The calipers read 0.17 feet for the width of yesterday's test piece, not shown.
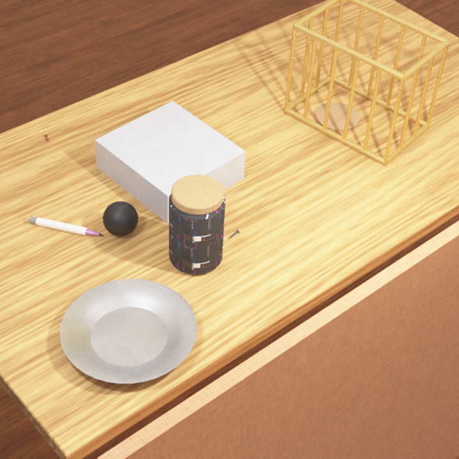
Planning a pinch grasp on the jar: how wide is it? roughly 0.3 feet
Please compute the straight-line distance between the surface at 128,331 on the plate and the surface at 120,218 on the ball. About 0.7 feet, straight-line.
